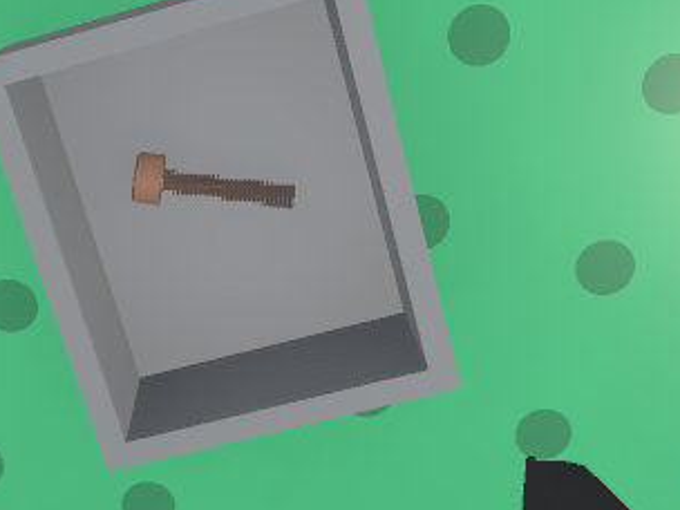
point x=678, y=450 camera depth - 9.8 inches
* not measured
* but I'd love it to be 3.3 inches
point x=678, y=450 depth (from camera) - 9.8 inches
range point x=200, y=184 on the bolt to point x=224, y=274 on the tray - 1 inch
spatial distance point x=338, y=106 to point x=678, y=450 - 4.8 inches
